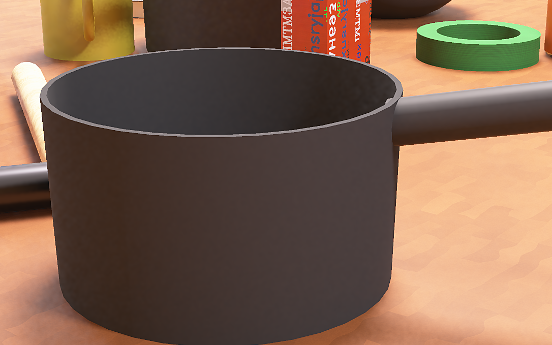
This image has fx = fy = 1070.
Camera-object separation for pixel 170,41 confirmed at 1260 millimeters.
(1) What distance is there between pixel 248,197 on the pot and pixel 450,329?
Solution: 146 millimeters
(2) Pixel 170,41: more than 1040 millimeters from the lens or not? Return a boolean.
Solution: True
